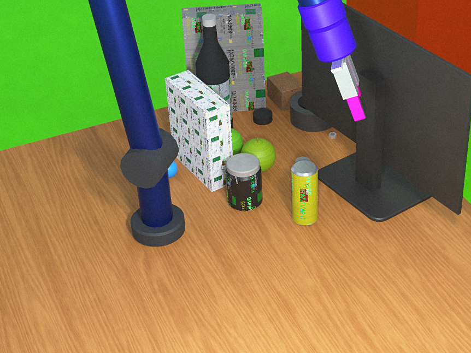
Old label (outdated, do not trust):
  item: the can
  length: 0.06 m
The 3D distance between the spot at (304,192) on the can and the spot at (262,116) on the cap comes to 0.41 m.
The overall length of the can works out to 0.14 m.
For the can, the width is 0.05 m.
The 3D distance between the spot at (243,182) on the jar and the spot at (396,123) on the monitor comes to 0.33 m.
